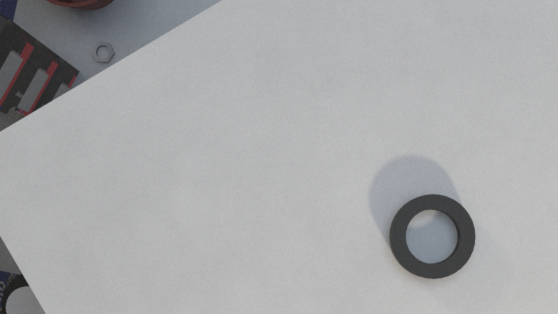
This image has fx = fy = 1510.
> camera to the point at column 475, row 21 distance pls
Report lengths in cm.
about 90.6 cm
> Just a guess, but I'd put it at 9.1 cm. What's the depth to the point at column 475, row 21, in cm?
about 90.6 cm
